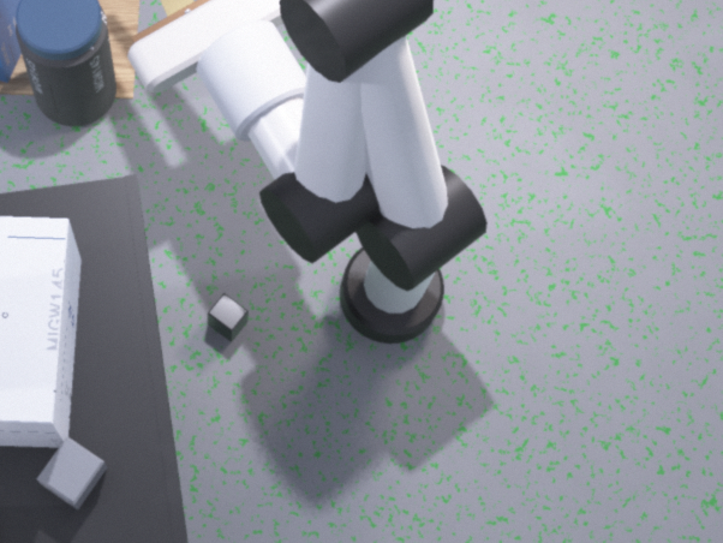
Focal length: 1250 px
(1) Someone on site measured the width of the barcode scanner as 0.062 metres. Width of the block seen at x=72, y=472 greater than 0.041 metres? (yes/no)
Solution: no
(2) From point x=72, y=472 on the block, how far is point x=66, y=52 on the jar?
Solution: about 0.391 metres
